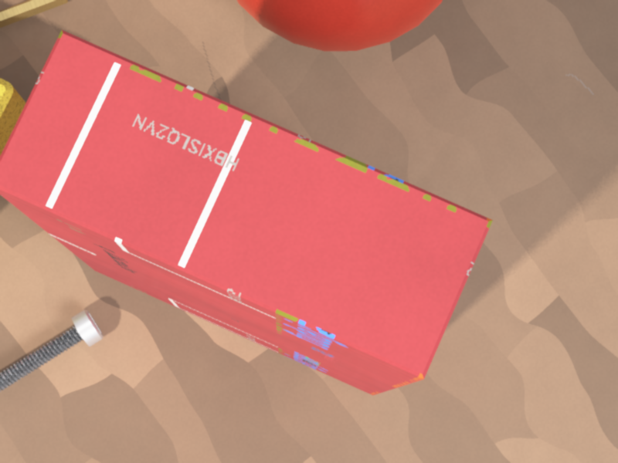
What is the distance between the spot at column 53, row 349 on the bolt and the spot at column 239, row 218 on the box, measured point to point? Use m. 0.179
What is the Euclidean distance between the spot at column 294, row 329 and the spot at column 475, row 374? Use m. 0.16
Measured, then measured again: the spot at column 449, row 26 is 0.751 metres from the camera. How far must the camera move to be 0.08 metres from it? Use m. 0.671
